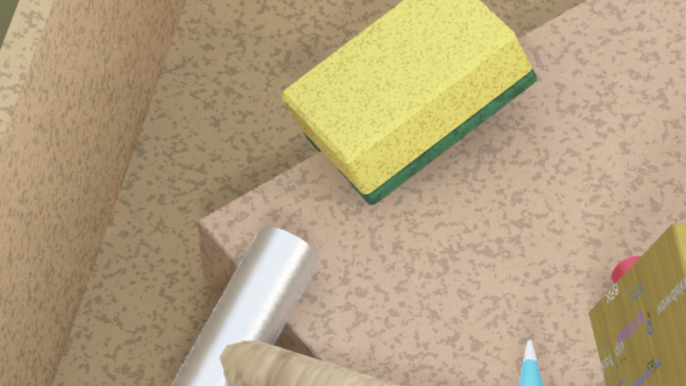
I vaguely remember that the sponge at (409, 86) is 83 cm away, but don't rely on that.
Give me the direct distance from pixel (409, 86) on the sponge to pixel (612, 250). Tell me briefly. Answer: The distance is about 10 cm.
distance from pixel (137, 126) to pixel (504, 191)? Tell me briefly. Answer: That's roughly 17 cm.
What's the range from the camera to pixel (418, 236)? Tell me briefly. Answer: It's roughly 141 cm from the lens.
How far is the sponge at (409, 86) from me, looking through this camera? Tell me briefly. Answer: Depth: 141 cm.
